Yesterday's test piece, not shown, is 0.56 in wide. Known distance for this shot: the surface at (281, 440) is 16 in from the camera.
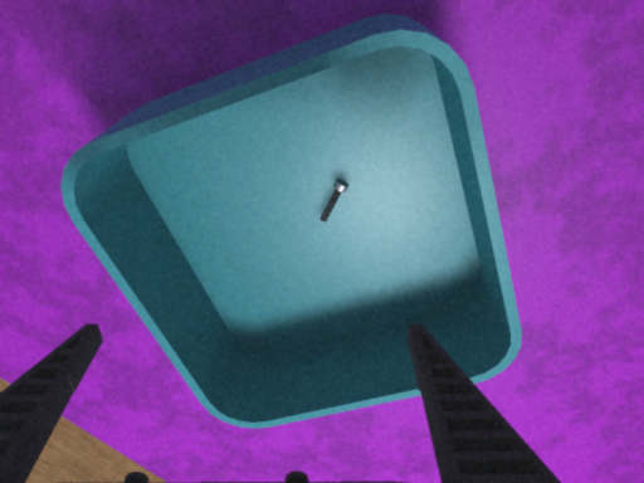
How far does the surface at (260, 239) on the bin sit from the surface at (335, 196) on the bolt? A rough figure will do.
2 in
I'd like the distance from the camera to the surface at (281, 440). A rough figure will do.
16 in
